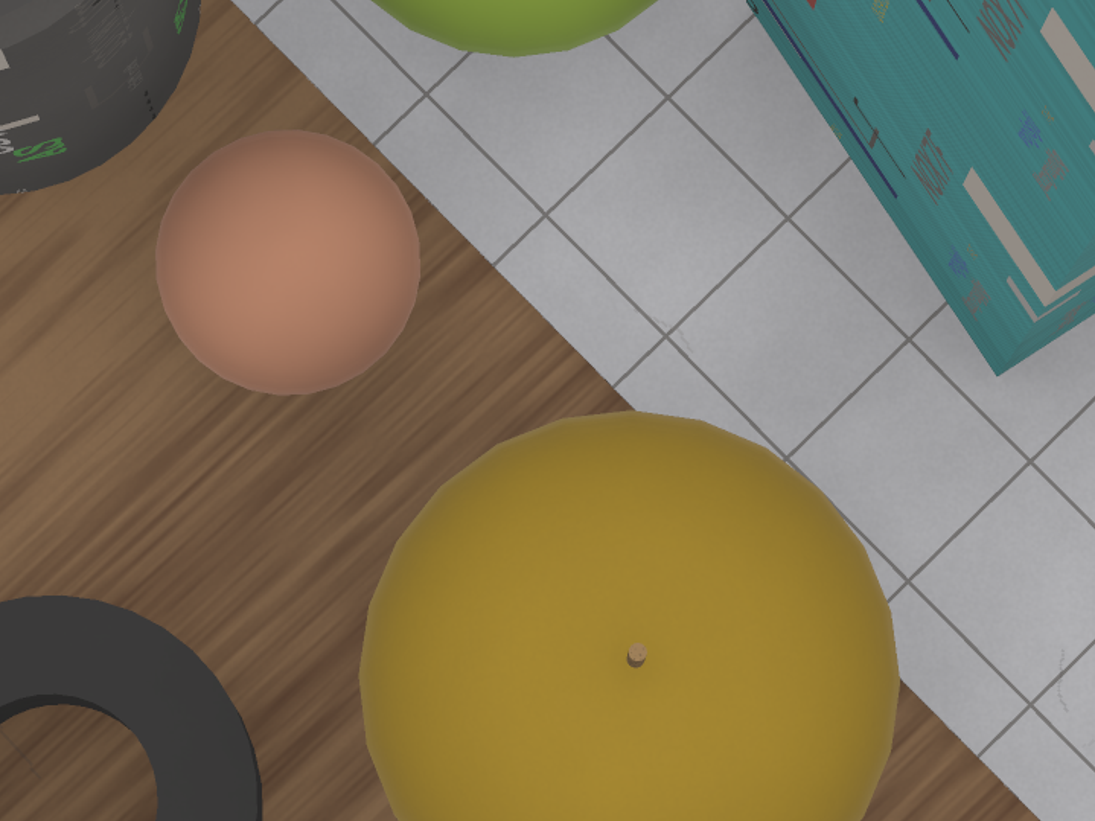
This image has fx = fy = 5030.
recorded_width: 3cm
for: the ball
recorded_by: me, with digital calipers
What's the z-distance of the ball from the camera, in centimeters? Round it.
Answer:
57cm
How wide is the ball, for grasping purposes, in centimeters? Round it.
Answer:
3cm
